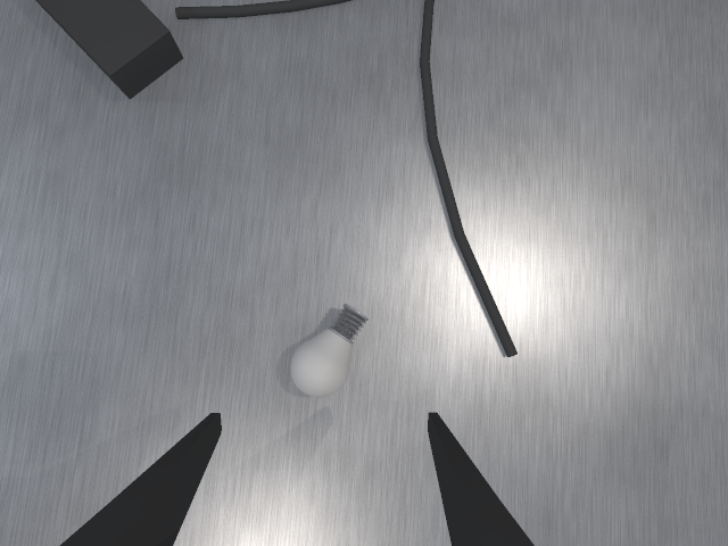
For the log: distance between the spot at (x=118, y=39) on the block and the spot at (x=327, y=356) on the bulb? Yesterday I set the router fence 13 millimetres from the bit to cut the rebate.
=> 147 millimetres.
